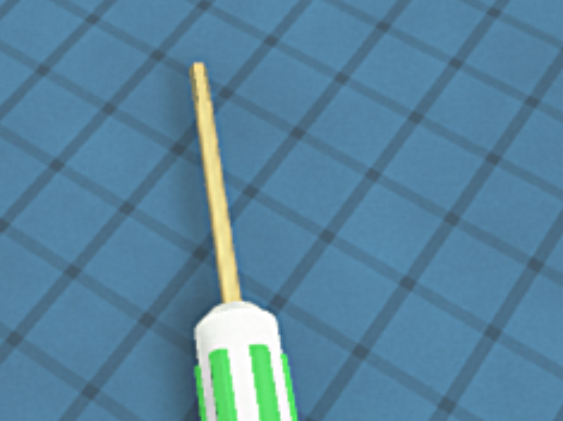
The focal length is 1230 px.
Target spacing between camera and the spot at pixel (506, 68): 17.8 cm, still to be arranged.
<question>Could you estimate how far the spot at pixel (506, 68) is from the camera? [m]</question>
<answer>0.27</answer>
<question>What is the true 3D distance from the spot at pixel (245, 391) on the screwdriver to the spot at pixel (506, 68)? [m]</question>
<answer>0.102</answer>
